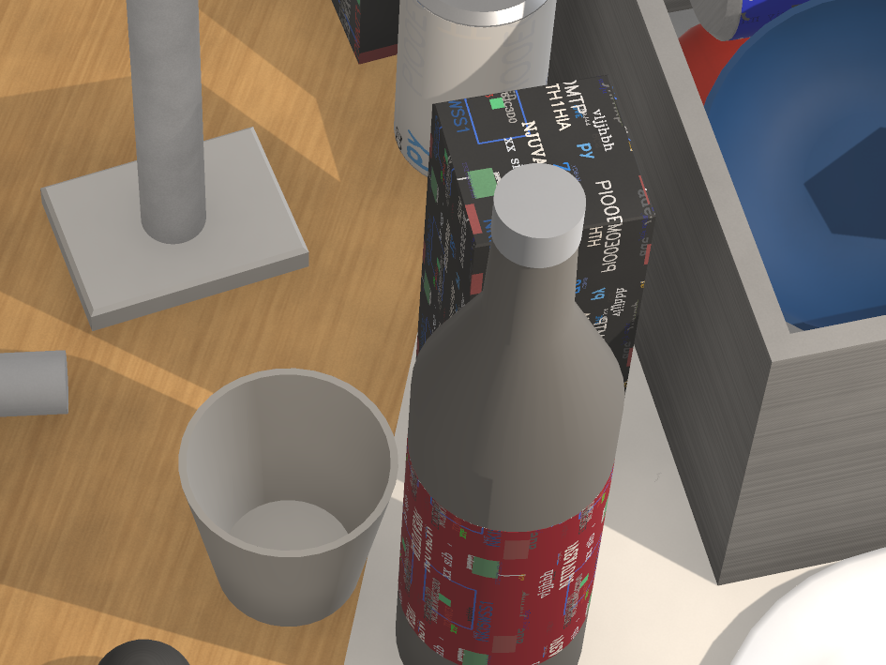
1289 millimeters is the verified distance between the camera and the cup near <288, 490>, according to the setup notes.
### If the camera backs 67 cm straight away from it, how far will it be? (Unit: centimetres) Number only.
195.9

